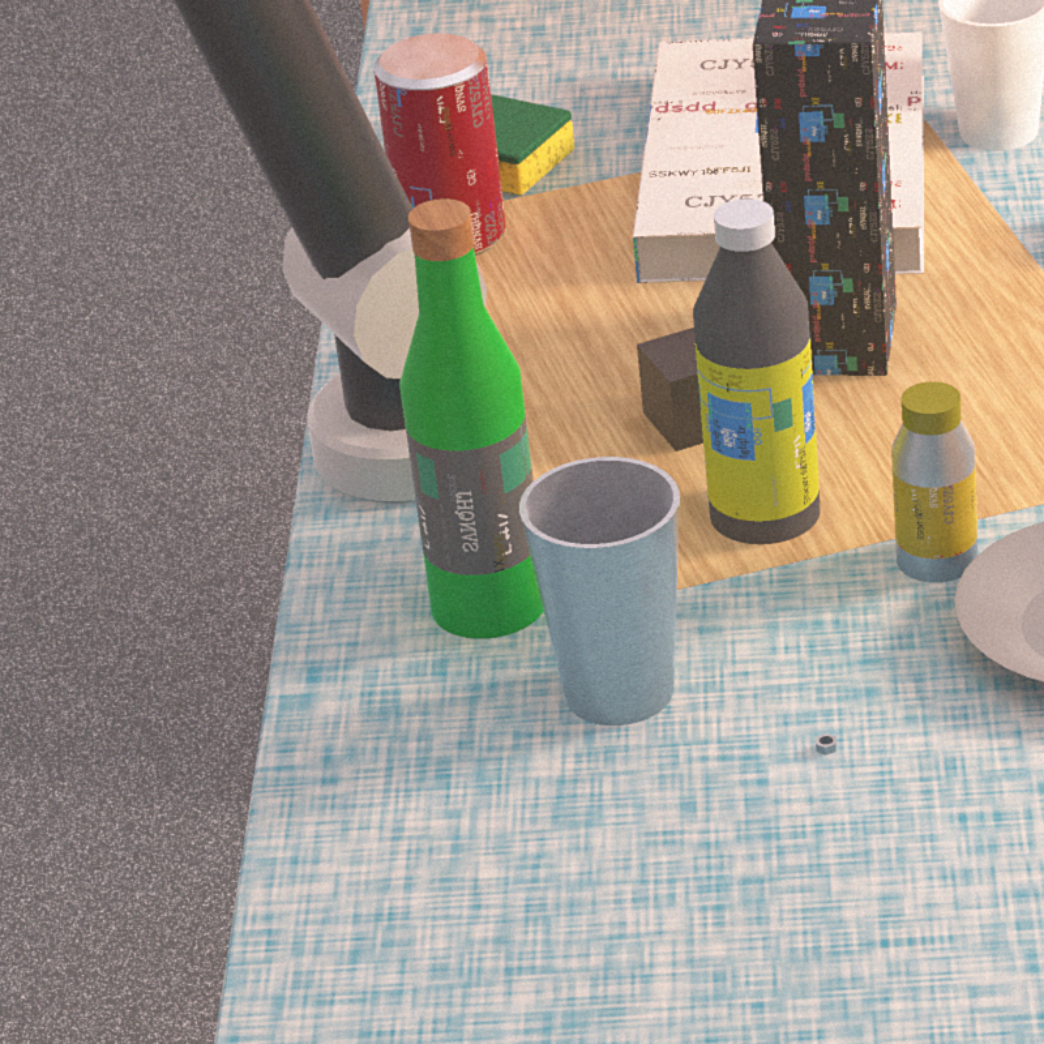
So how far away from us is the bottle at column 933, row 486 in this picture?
1.81 m
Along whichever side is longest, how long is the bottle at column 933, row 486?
0.11 m
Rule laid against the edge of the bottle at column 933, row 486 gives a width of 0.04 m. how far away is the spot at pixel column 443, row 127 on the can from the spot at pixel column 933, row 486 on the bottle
0.43 m
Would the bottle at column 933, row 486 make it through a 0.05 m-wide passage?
Yep
